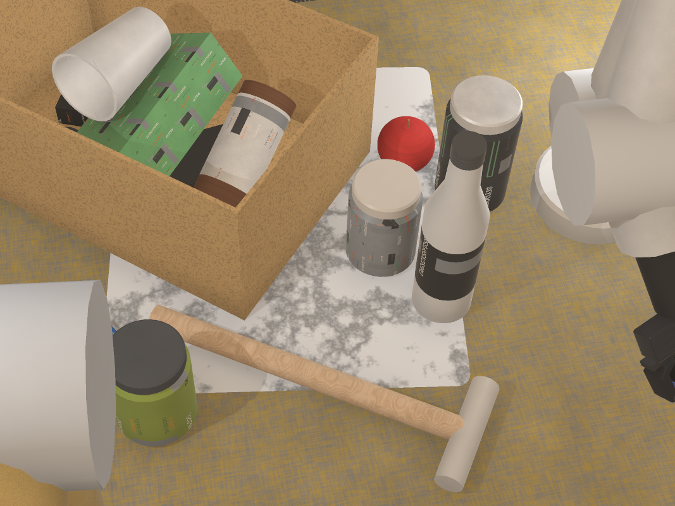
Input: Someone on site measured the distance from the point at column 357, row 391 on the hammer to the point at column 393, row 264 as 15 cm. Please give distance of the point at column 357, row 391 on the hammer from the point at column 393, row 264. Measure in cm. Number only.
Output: 15
